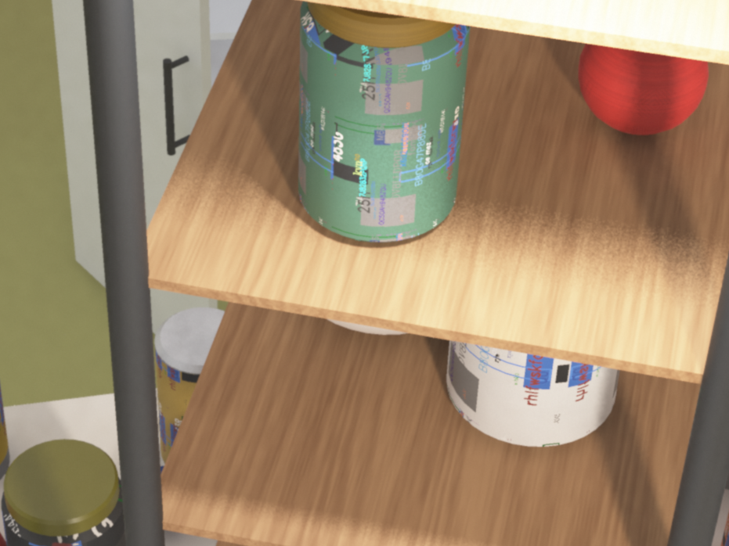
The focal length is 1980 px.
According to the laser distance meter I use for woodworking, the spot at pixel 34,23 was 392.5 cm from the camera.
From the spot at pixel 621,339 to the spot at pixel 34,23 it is 309.1 cm.
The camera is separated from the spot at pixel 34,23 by 392.5 cm.
